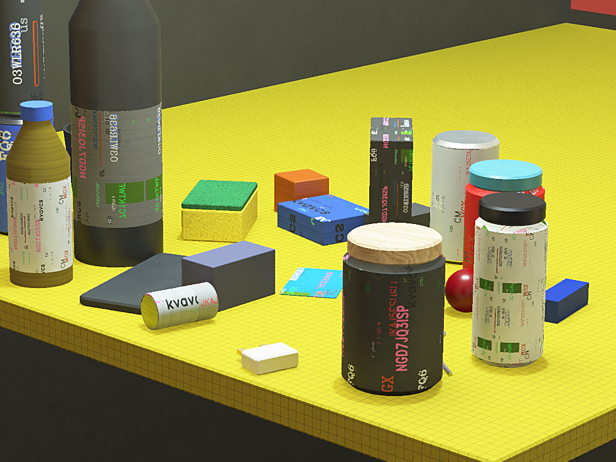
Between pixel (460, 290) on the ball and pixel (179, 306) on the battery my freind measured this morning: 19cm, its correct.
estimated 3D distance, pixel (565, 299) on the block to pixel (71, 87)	39cm.
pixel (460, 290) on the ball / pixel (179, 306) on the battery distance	19cm.
